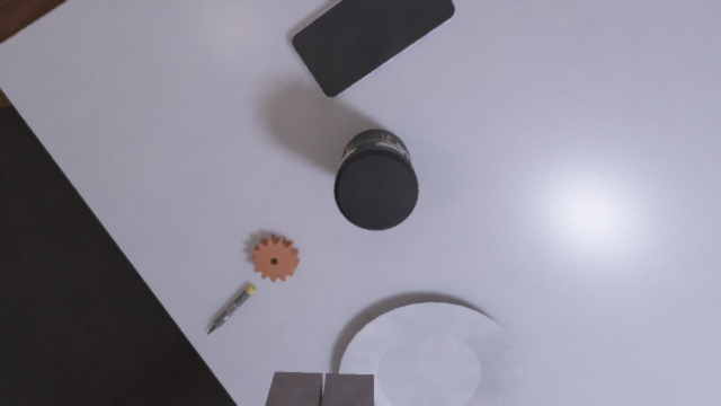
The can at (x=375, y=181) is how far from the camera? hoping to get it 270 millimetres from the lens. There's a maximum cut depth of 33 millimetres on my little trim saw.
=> It's about 375 millimetres away.
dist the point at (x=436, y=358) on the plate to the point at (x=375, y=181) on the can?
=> Close to 297 millimetres.
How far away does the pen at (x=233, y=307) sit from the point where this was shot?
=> I'd estimate 538 millimetres.
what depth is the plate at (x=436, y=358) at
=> Roughly 561 millimetres.
